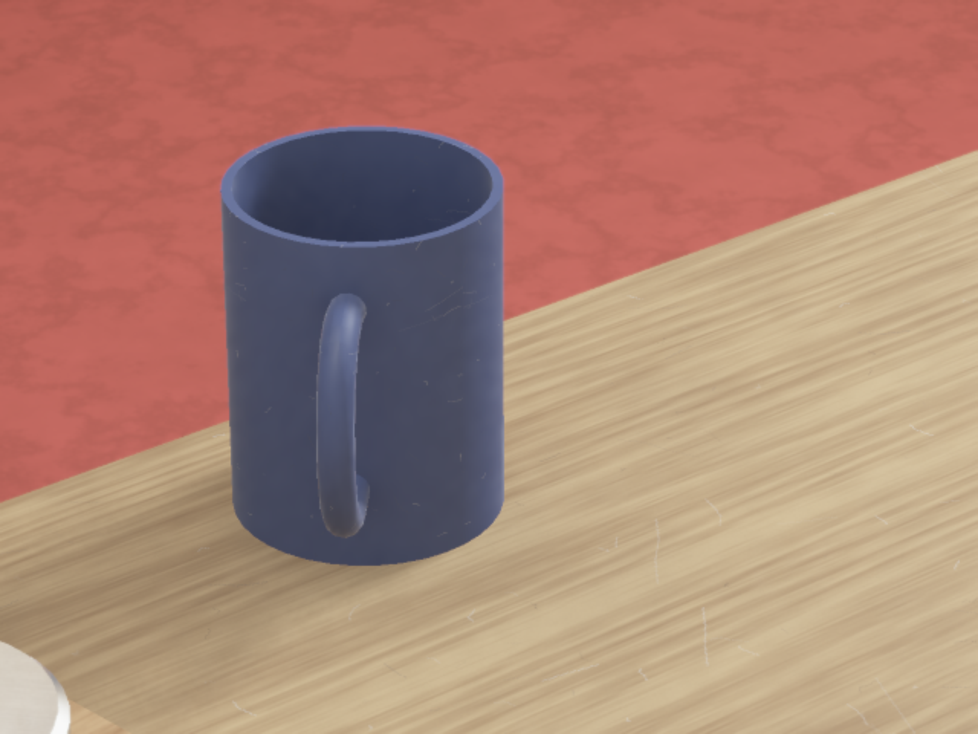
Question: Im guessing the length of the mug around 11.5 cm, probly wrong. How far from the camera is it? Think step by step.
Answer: Physical size ≈ 12.2 cm
Opposite edges: (362, 126), (362, 565)
Apparent size = 565 - 126 = 439 px
Focal length ≈ 3840 px
Depth = focal length · physical size / apparent size = 3840 · 12.2 / 439 = 106.7 cm
